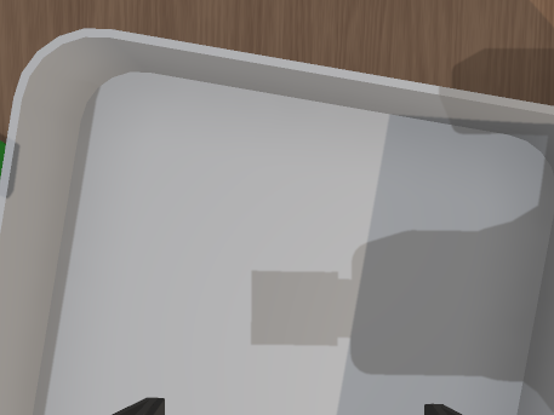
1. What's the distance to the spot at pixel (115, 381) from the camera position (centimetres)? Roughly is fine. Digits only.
30
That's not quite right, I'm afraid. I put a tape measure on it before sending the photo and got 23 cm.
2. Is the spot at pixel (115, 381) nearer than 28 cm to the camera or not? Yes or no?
yes
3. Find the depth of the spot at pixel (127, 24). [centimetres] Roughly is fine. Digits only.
23
